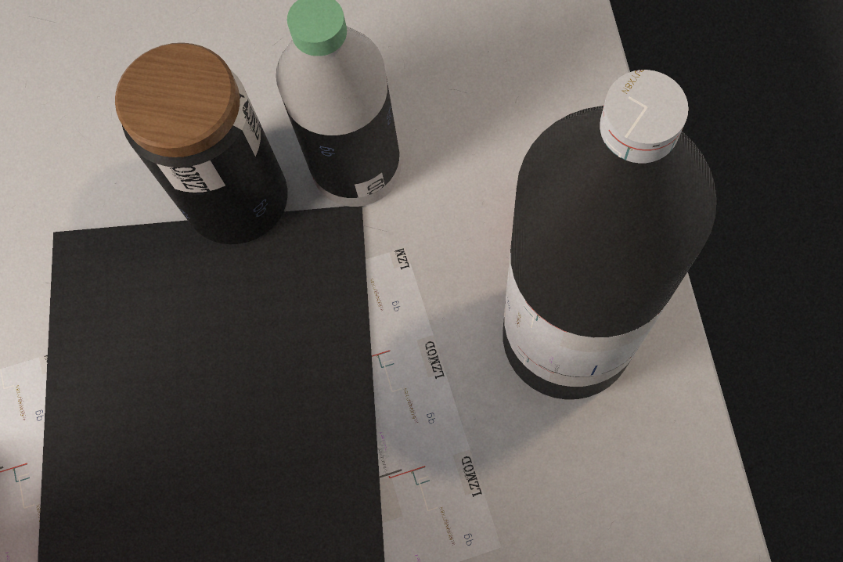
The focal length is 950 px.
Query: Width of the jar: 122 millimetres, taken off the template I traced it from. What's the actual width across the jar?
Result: 122 millimetres
